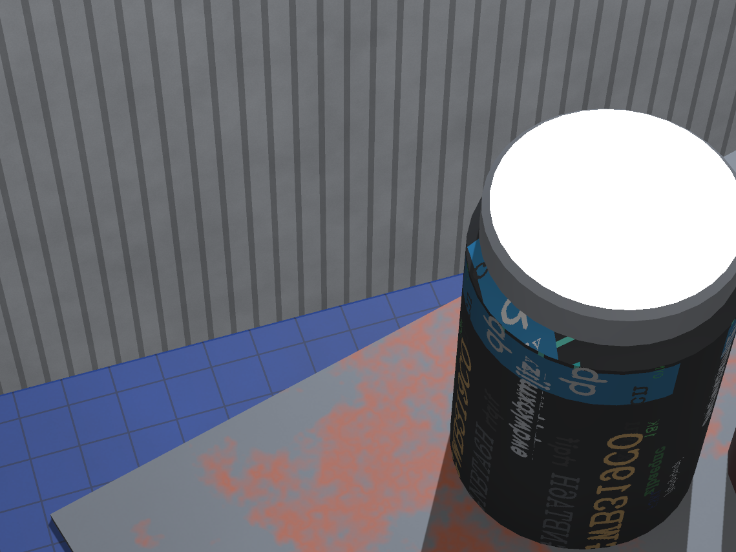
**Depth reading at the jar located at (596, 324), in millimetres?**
471 mm

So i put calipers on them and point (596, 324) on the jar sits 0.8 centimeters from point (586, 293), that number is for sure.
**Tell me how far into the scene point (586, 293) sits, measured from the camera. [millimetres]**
462 mm

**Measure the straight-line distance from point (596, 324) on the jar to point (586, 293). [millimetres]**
8 mm

